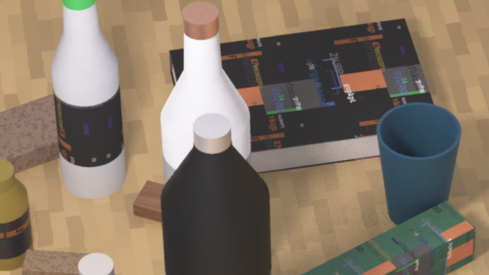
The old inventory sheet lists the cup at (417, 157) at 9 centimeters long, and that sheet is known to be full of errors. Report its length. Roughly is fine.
About 10 centimeters

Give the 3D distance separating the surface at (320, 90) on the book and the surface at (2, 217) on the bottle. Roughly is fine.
About 35 centimeters

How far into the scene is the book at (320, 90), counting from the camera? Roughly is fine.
About 266 centimeters

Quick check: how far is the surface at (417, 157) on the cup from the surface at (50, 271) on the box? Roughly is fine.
About 34 centimeters

